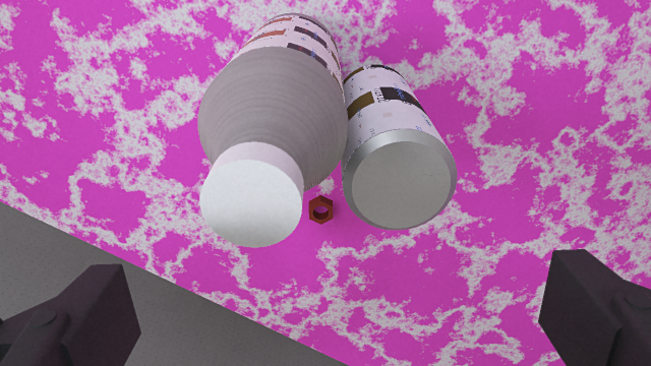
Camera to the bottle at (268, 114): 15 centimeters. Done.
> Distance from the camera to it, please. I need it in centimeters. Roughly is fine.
It's 15 centimeters away.
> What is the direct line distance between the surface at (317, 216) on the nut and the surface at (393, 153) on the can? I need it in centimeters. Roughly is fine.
18 centimeters
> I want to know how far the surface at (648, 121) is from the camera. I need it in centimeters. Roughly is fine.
33 centimeters from the camera.
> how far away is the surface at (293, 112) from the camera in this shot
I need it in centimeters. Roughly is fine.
That's 15 centimeters.
